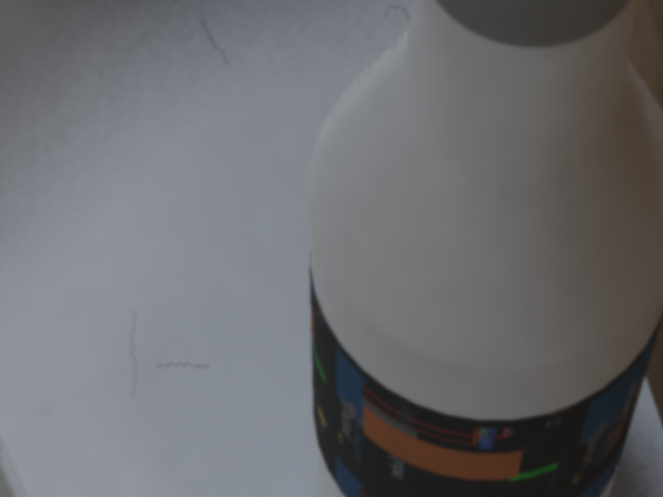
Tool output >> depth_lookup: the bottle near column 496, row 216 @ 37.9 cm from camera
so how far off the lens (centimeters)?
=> 37.9
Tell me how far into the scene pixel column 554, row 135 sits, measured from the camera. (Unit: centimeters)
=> 36.4
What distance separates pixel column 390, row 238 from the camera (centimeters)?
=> 39.3
